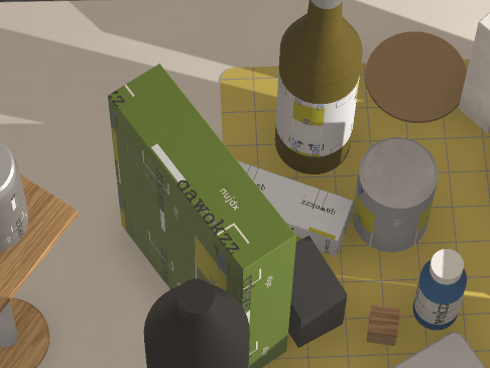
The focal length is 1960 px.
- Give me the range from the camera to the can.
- 1.82m
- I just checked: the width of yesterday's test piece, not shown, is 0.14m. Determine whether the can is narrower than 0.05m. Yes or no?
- no
